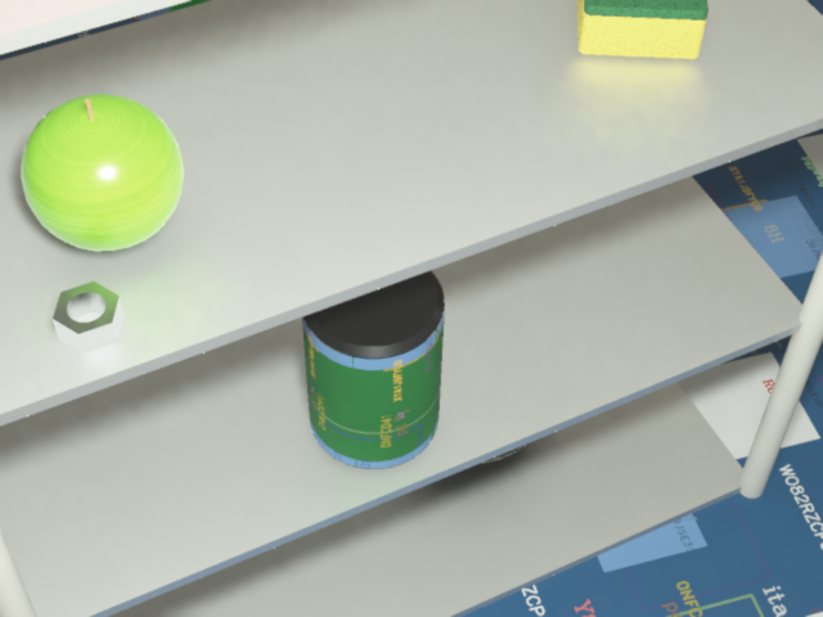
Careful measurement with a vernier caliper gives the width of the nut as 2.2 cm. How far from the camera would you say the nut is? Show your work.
True span ≈ 2.2 cm (your figure)
Edge pixels: (56, 328), (120, 306)
Span in pixels = √((120 - 56)² + (328 - 306)²) = 68 px
Focal length ≈ 1390 px
Distance = focal length × true span / span in pixels = 1390 × 2.2 / 68 = 45.0 cm
